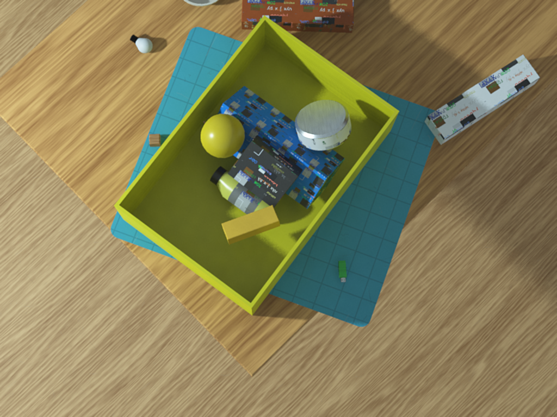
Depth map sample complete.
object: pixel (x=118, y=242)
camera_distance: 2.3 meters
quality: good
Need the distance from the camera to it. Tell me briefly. Depth: 2.3 meters.
